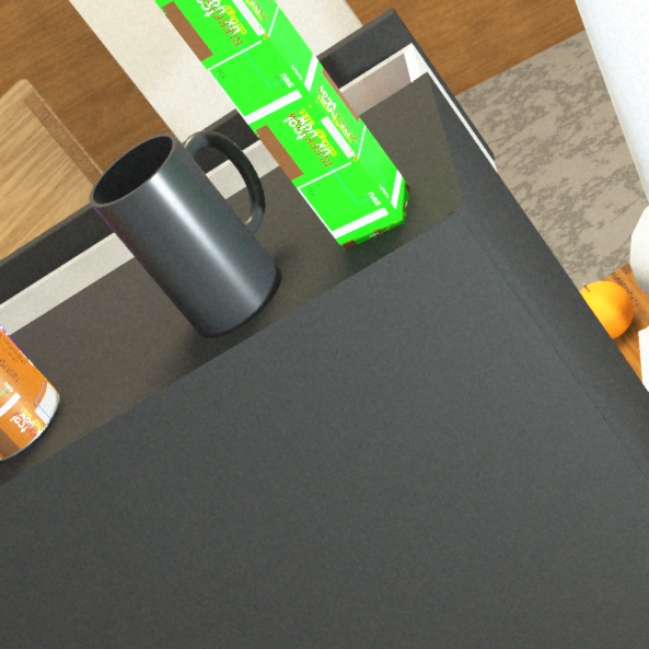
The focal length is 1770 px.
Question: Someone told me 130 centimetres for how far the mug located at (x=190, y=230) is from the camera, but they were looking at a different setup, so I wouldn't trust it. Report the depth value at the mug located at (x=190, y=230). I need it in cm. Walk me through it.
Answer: Real span: about 12.8 cm
Endpoints: (138, 144), (269, 301)
Span in pixels = sqrt((269 - 138)^2 + (301 - 144)^2) = 204 px
Distance = focal length * real span / span in pixels = 1770 * 12.8 / 204 = 111.1 cm
